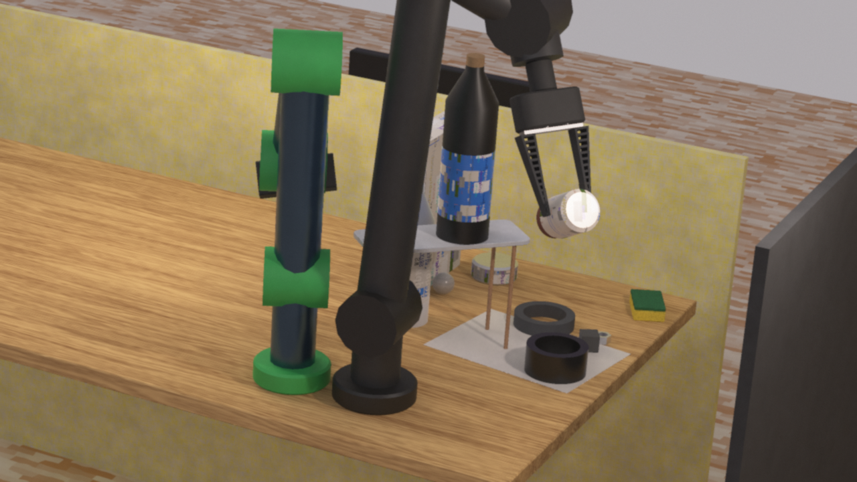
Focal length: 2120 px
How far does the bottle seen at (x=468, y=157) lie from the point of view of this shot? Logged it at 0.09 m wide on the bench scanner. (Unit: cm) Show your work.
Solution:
Real span = 9.0 cm (from the question)
Edges: (442, 146), (495, 150)
Span in the image = √((495 − 442)² + (150 − 146)²) = 53 px
Depth = focal length × real span / span in the image = 2120 × 9.0 / 53 = 360.0 cm
